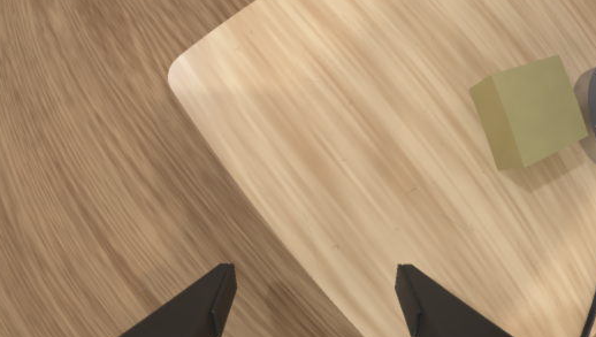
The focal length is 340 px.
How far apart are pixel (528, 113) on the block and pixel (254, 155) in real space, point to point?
roughly 12.8 cm
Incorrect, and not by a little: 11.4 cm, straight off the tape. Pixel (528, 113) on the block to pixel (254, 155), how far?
11.4 cm
